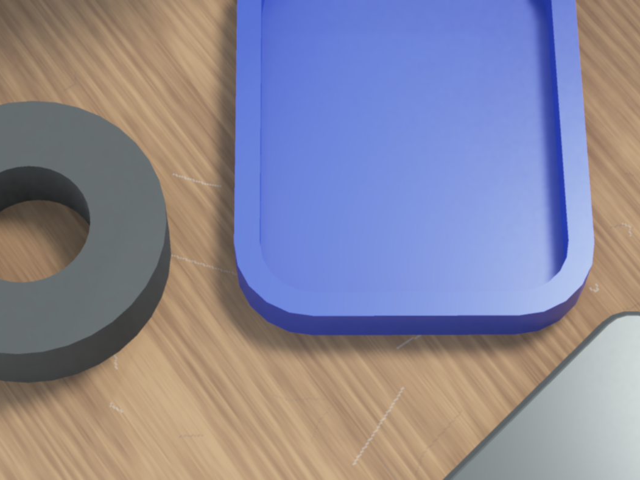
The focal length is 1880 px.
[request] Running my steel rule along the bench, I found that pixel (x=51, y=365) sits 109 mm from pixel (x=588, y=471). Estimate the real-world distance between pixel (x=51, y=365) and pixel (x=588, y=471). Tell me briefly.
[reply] Straight line: 109 mm.
